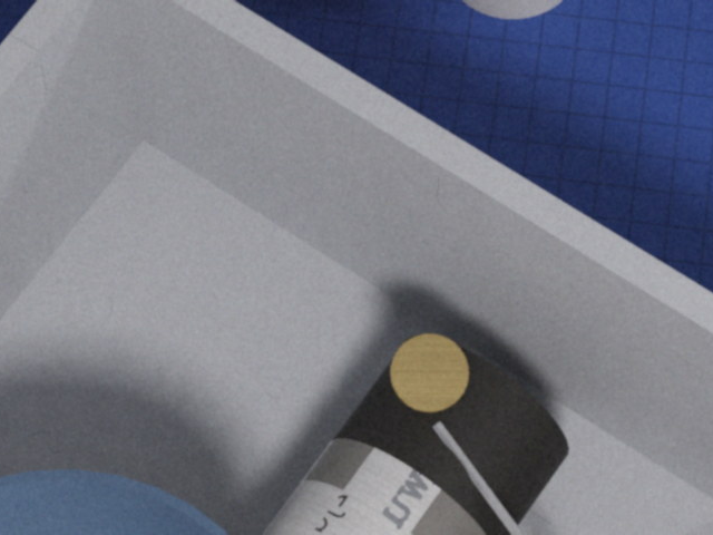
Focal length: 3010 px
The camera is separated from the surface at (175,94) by 0.927 m.
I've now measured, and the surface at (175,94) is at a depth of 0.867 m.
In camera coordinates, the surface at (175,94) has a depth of 0.867 m.
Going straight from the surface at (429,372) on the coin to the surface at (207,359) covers 0.094 m.
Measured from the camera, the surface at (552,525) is 0.864 m away.
